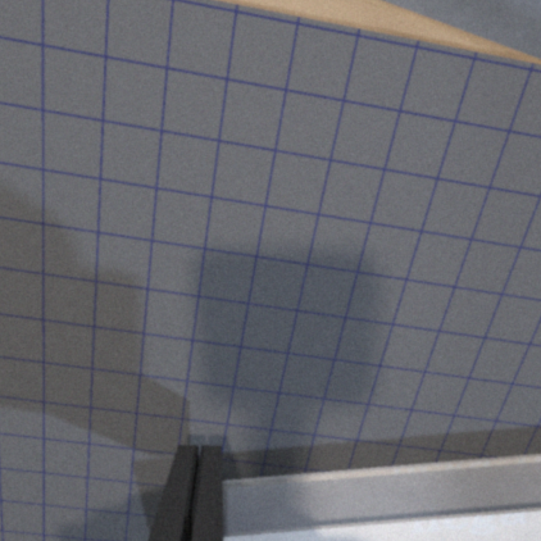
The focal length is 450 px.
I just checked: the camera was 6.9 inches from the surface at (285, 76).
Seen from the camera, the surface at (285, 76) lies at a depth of 6.9 inches.
